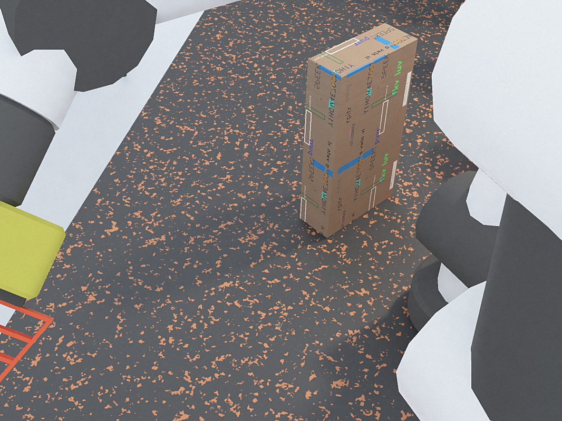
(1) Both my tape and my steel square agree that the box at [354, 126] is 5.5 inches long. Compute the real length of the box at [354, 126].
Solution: 5.5 inches
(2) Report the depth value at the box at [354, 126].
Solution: 18.4 inches
